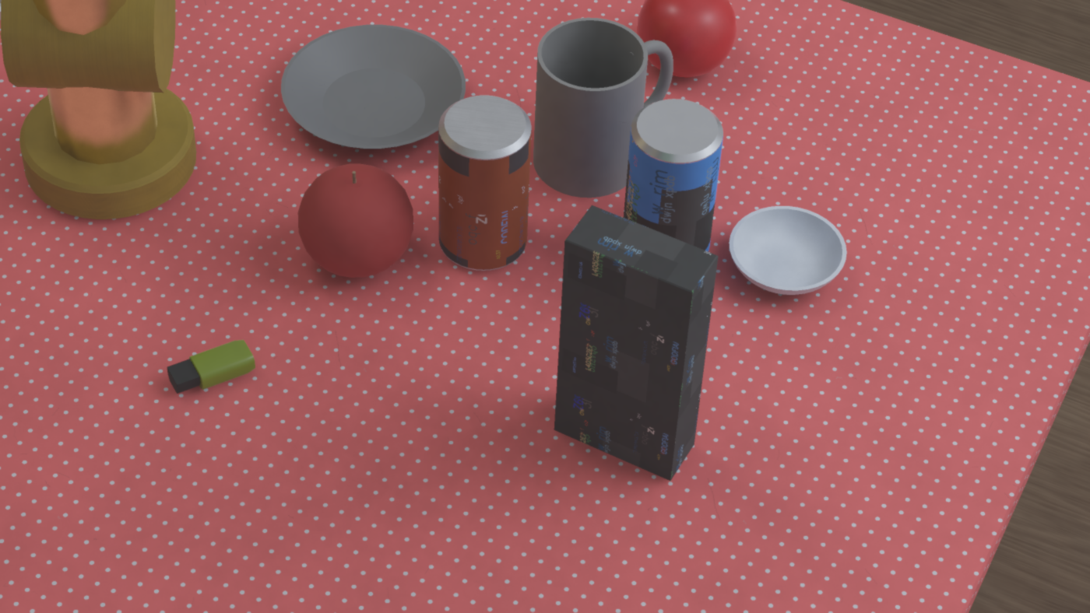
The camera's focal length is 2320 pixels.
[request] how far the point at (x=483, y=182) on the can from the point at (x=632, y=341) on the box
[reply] 0.7 feet.
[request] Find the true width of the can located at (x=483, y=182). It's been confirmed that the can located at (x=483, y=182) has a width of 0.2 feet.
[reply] 0.2 feet.
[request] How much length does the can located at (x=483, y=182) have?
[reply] 0.4 feet.
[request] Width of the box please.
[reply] 0.3 feet.
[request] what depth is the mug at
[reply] 5.3 feet.
